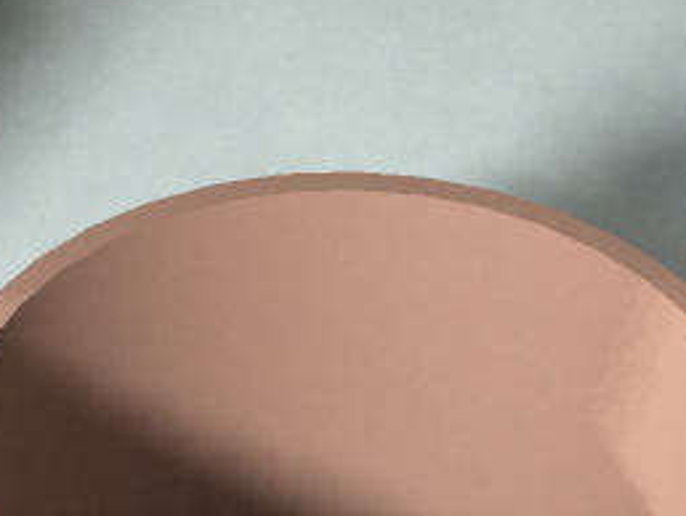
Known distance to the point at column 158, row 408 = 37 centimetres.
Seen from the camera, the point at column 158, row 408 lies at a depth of 37 centimetres.
